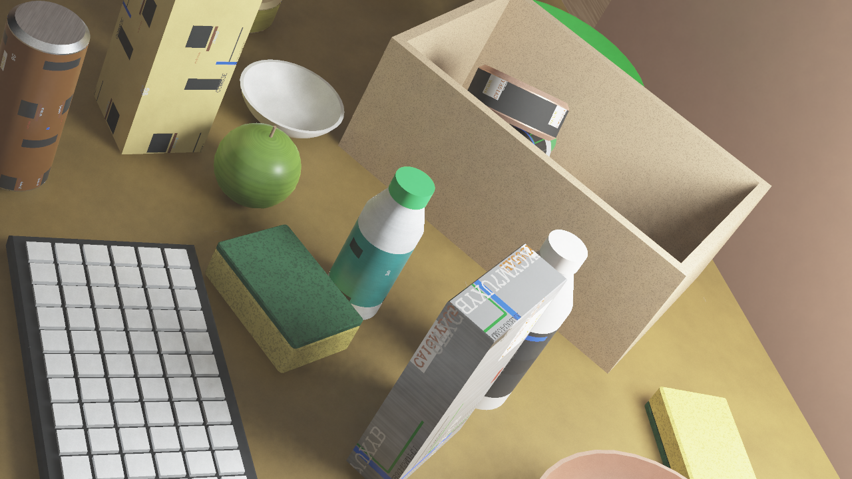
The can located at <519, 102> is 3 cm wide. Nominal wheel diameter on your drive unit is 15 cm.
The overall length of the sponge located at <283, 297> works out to 9 cm.
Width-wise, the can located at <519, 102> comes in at 3 cm.
